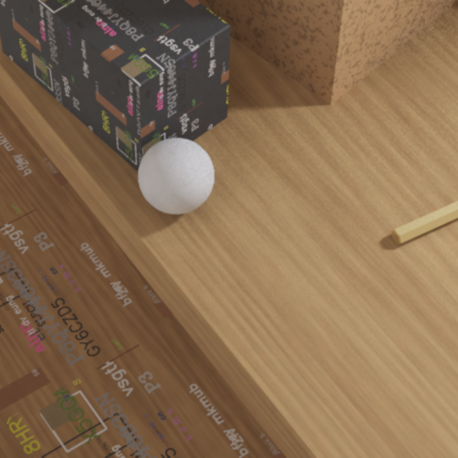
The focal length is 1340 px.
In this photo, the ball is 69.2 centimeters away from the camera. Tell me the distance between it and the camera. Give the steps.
Depth = 69.2 cm (as stated)
So the depth is 69.2 cm.
